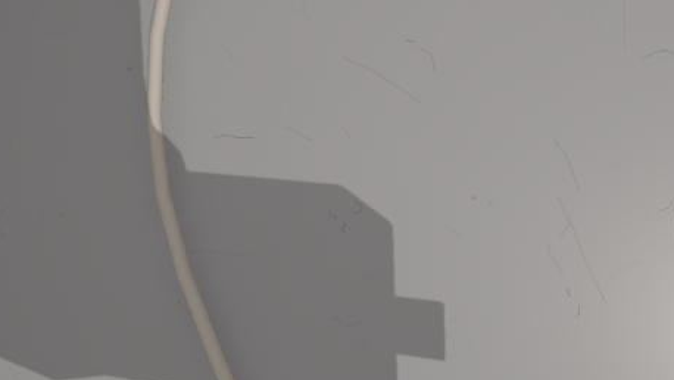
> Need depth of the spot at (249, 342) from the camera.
Around 6.3 inches
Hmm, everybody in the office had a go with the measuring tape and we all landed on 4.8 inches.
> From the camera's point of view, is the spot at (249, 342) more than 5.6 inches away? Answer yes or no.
No
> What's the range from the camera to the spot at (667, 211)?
Around 4.2 inches
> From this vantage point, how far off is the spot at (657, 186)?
Around 4.2 inches
